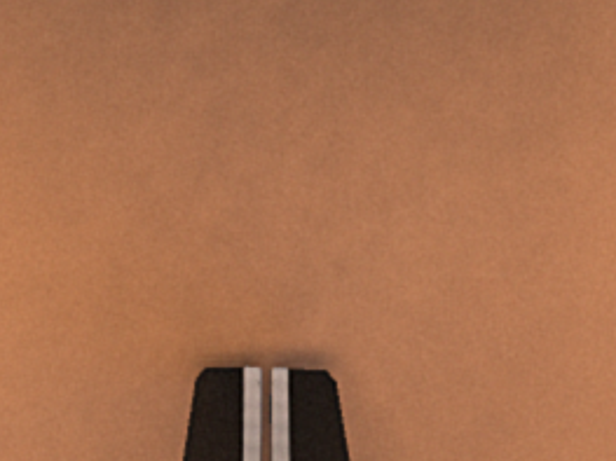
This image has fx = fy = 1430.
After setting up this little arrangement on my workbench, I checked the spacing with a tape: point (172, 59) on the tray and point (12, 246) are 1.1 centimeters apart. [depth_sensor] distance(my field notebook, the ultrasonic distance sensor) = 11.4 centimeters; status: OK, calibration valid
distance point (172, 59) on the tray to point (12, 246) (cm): 1.1
